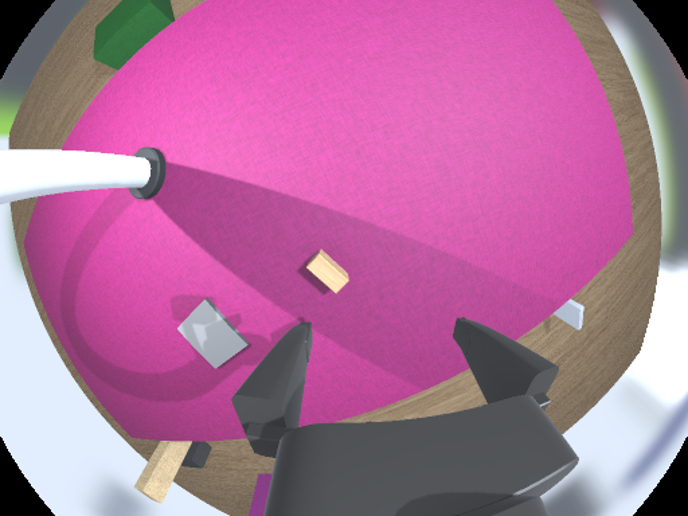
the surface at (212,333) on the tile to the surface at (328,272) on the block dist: 242 mm
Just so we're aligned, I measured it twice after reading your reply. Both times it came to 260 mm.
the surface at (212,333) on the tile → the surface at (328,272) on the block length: 260 mm
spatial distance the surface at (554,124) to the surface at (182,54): 764 mm
